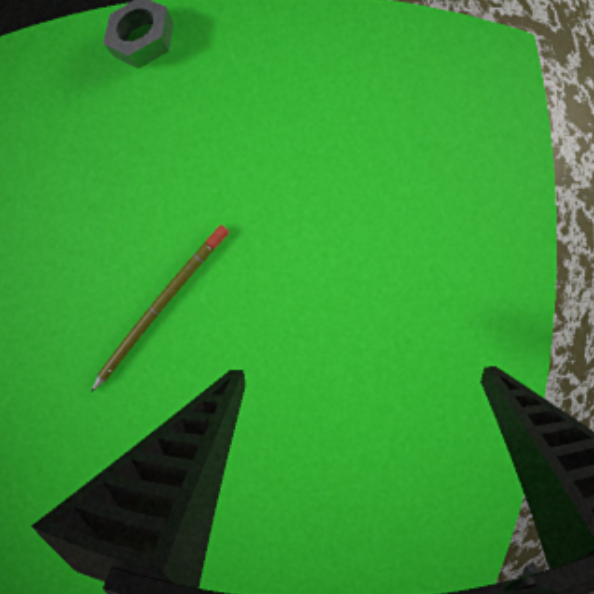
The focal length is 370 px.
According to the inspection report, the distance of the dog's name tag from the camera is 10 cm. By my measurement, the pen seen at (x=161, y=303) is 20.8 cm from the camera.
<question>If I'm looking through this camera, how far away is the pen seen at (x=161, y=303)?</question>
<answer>20.8 cm</answer>
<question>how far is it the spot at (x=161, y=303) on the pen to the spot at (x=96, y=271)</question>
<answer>4.9 cm</answer>
